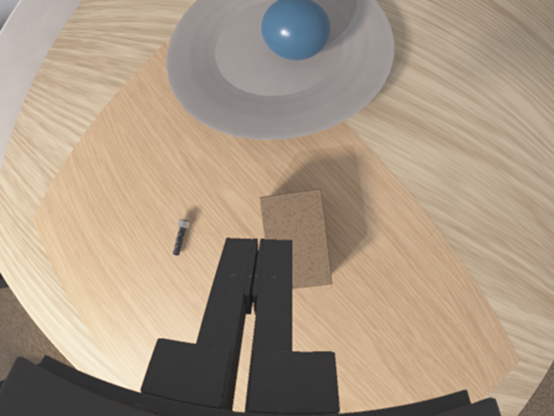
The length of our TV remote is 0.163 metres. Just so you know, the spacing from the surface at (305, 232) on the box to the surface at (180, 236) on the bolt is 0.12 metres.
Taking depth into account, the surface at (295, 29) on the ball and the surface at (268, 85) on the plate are 0.068 metres apart.
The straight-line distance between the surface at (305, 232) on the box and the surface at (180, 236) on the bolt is 0.12 metres.
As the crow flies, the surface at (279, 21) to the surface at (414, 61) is 0.15 metres.
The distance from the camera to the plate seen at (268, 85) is 0.238 metres.
